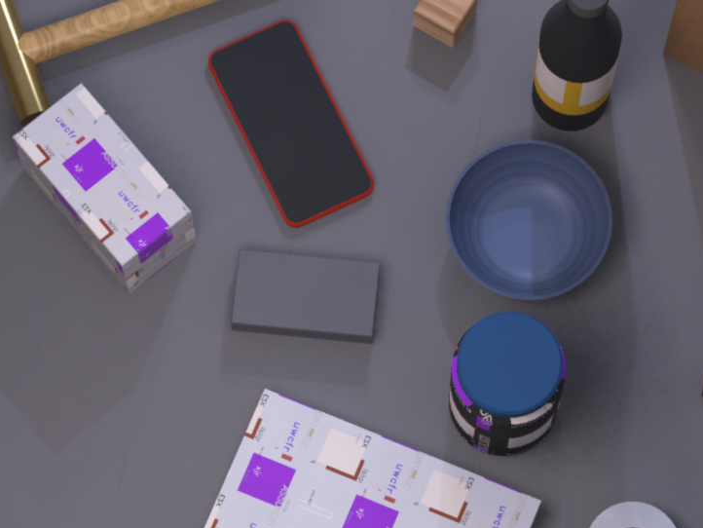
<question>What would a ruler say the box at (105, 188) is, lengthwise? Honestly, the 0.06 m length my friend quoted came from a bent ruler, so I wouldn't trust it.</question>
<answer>Approximately 0.15 m.</answer>
